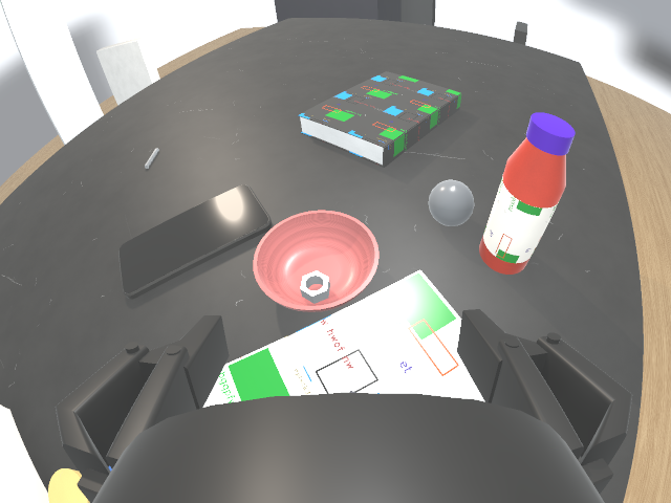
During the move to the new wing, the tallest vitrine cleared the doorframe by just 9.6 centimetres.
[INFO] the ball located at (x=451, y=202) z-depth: 25.3 centimetres
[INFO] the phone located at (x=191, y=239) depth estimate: 28.5 centimetres
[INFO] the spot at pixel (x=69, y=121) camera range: 119.6 centimetres
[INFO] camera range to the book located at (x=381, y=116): 36.3 centimetres
